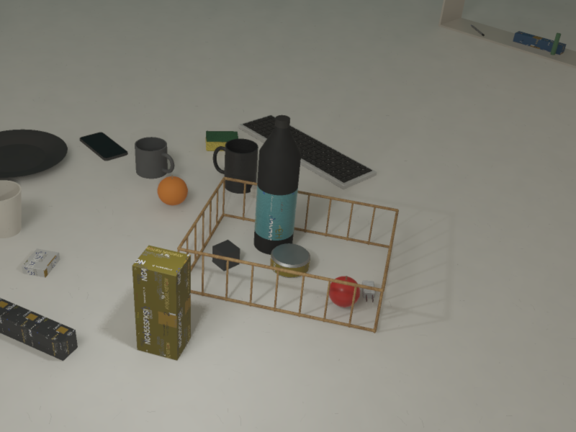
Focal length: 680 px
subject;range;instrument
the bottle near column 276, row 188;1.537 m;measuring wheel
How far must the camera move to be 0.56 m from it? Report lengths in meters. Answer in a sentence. Going by the figure you gave, it's 0.977 m.
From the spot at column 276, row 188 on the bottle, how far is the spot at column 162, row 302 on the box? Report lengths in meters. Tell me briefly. 0.416 m
